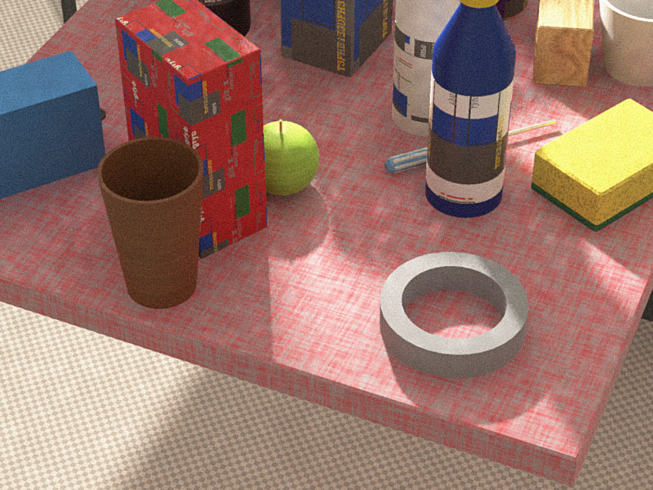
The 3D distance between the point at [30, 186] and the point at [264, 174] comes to 207 millimeters.
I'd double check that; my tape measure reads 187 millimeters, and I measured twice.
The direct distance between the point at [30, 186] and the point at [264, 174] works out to 187 millimeters.
